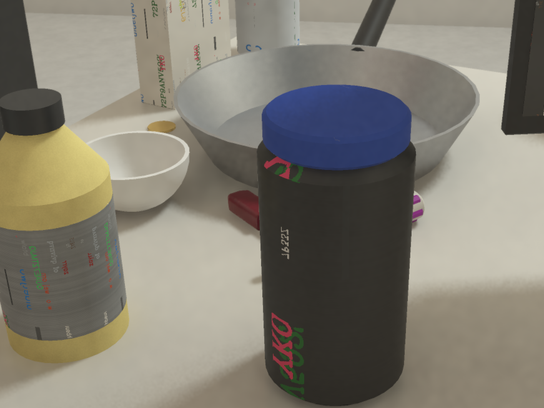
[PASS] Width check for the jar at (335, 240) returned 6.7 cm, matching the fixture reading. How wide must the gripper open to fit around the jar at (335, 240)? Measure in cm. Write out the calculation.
Actual span = 6.7 cm (from the question)
No estimate is needed, so the answer is 6.7 cm.
